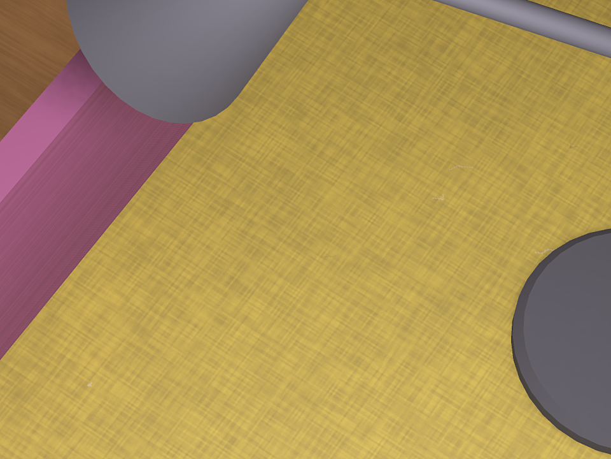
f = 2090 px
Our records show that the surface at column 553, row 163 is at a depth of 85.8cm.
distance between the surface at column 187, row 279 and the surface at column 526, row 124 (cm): 15.6
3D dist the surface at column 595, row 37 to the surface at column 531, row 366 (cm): 20
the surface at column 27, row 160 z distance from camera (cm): 73.7
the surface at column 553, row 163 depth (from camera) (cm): 85.8
